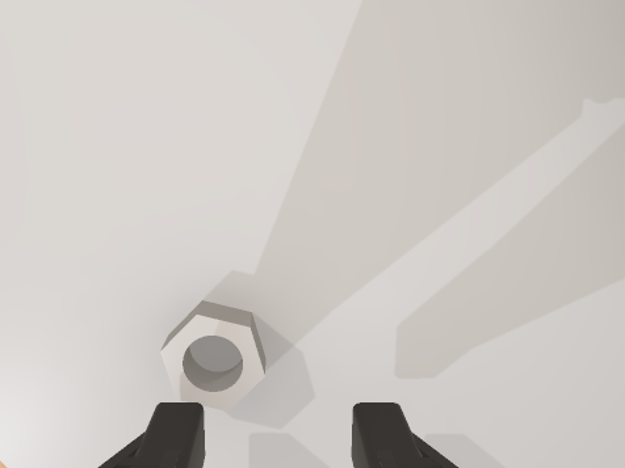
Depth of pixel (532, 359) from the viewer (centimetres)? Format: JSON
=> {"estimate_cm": 13.1}
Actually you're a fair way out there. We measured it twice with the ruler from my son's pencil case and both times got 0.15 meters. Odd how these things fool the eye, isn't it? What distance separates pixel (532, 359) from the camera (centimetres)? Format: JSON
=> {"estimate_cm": 15}
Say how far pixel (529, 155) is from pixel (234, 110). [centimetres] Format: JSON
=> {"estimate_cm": 7.1}
